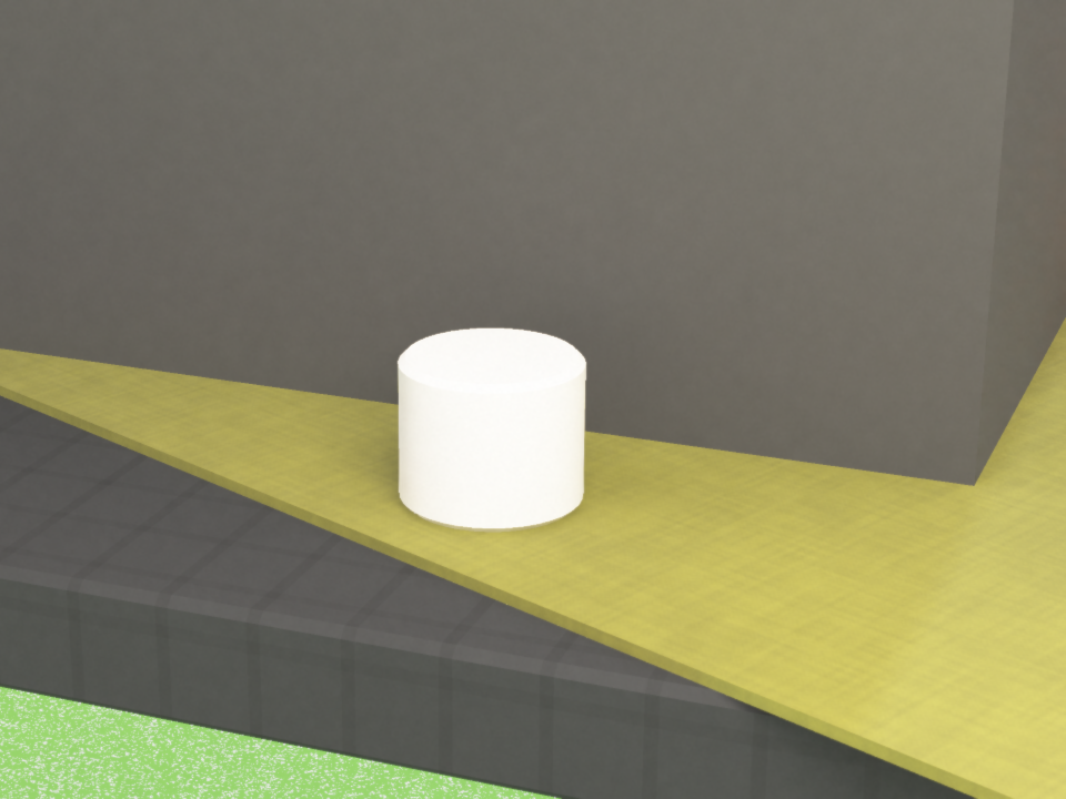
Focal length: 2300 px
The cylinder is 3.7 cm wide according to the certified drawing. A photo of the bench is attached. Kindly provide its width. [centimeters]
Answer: 3.7 cm
